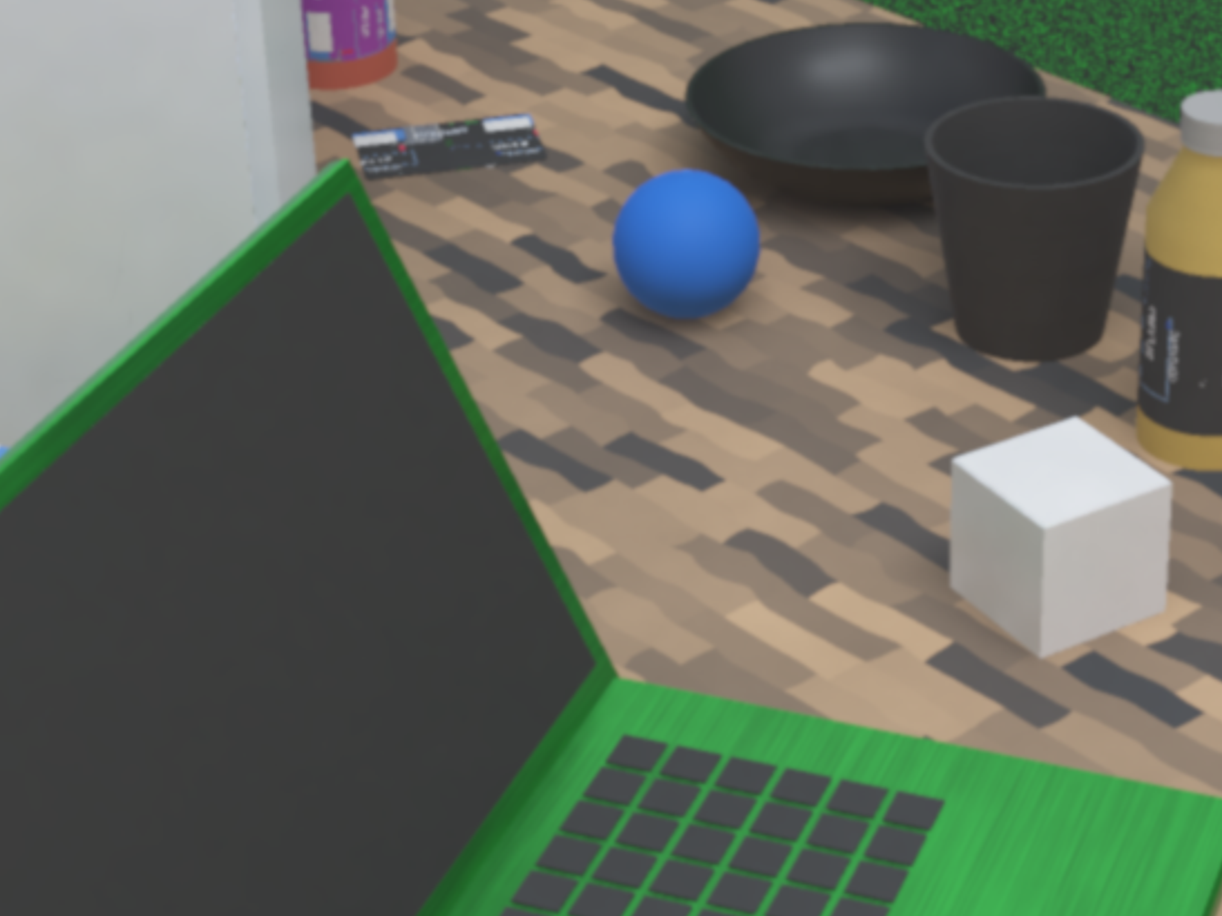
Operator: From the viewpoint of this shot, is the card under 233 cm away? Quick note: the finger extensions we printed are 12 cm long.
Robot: yes
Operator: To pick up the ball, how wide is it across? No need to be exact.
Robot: 6 cm
